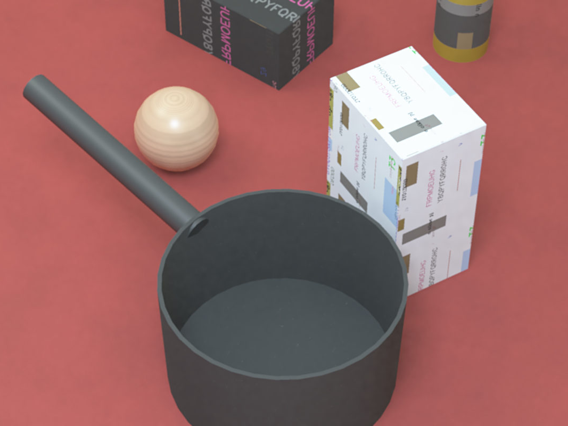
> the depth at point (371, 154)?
46 inches
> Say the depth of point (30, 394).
46.4 inches
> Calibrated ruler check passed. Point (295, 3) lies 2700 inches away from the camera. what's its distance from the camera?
About 54.1 inches, going by the photo. Is 2700 inches a typo?
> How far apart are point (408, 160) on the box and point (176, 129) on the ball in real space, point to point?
9 inches
